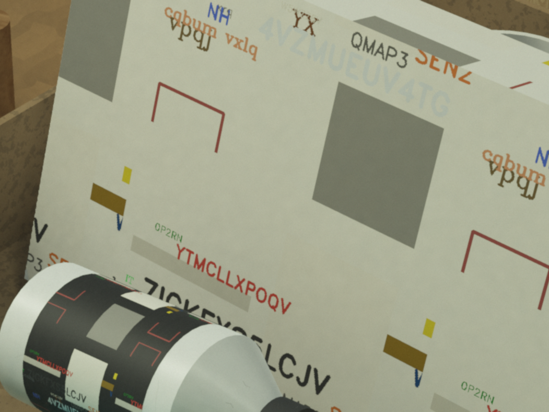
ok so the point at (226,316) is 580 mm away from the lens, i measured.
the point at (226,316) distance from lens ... 580 mm.
